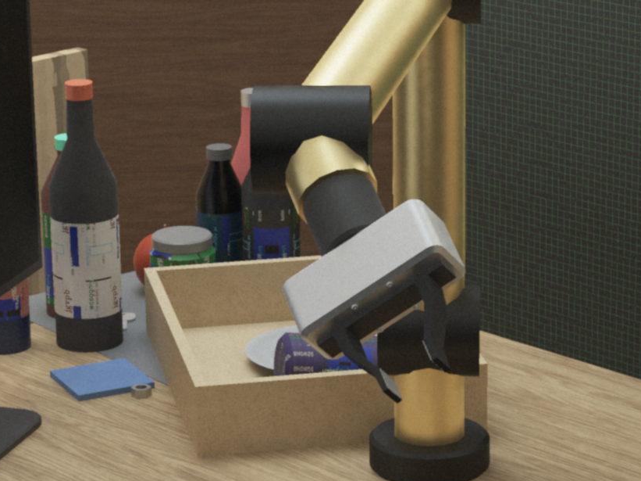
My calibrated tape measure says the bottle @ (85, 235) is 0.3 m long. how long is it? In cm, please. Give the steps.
Real size ≈ 30.0 cm (from the question)
There's nothing to calculate: the length is 30.0 cm.
